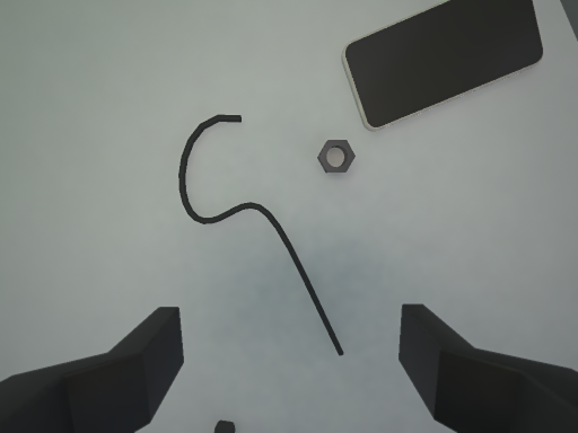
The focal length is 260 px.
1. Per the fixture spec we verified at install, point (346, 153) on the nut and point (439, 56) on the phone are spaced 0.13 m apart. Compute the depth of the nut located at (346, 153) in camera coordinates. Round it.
0.27 m
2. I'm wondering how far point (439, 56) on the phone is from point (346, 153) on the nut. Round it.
0.13 m
